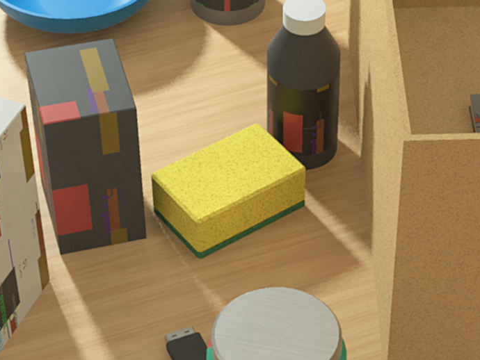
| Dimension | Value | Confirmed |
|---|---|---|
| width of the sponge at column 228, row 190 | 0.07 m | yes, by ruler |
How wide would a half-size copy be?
0.035 m

